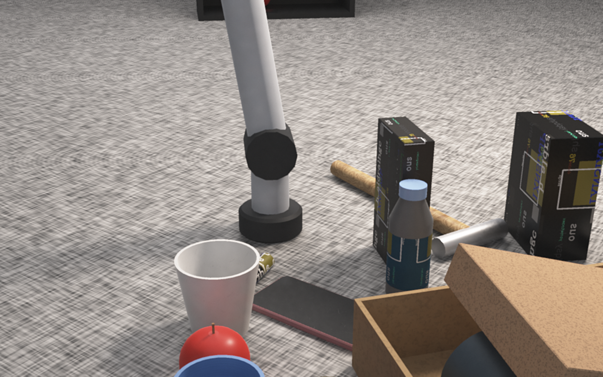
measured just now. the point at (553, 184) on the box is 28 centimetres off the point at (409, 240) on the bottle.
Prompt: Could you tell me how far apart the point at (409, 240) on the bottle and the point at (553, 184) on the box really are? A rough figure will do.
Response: It comes to 28 centimetres.

